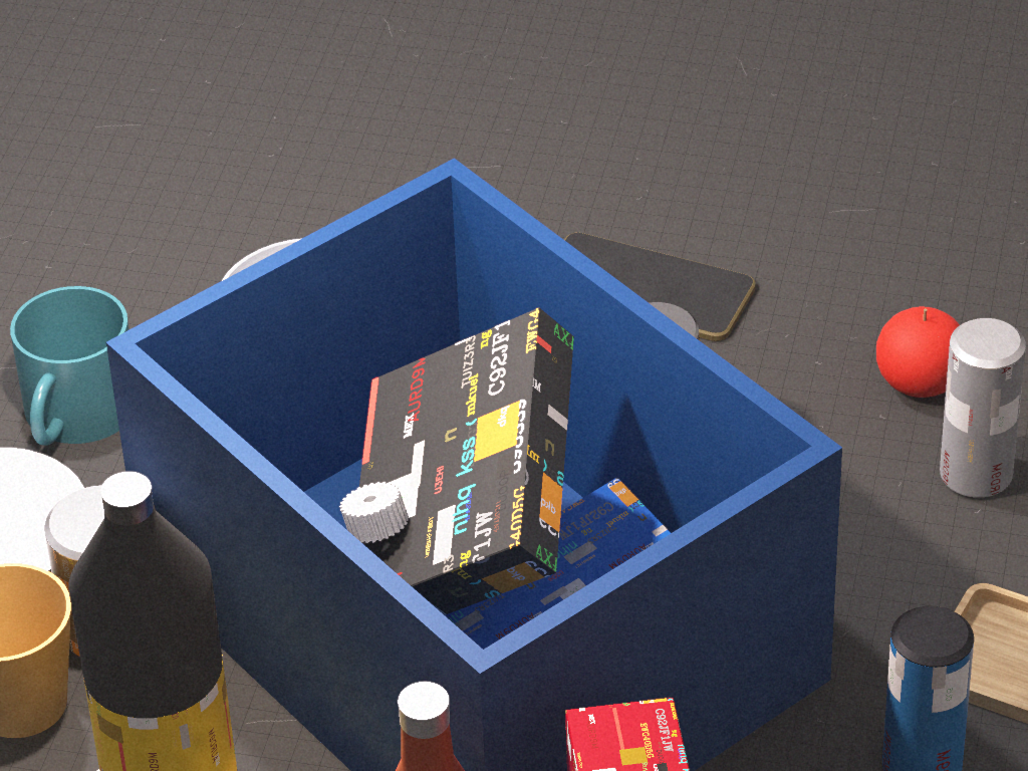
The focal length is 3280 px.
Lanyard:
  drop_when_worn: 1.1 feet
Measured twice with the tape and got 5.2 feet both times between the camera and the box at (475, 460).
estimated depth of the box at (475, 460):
5.2 feet.
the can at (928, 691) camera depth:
5.1 feet.
